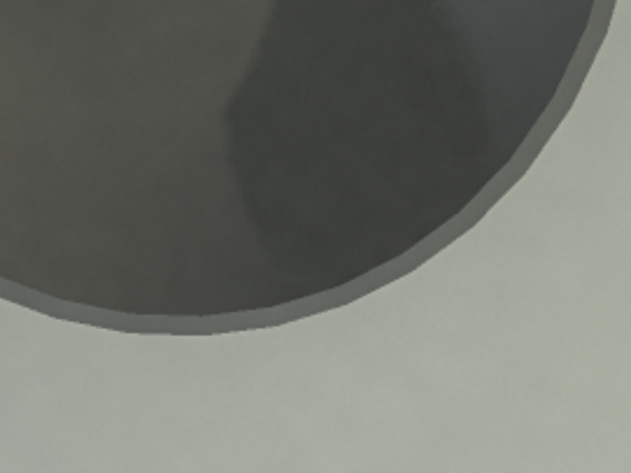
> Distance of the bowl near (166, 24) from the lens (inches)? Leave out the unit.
7
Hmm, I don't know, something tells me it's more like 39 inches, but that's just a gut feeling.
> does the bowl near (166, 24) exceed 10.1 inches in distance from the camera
no
